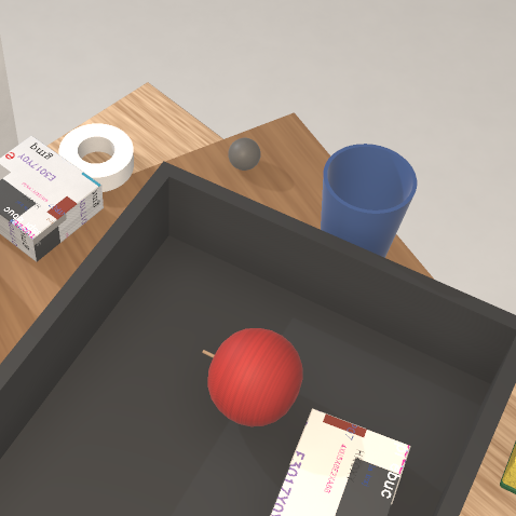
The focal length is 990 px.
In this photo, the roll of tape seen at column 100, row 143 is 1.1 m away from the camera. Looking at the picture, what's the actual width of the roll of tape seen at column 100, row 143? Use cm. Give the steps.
Depth ≈ 110.0 cm, as given
Endpoints: (74, 128), (130, 176)
Size in the image = √((130 - 74)² + (176 - 128)²) = 74 px
Physical size = depth · size in the image / focal length = 110.0 · 74 / 990 = 8.2 cm
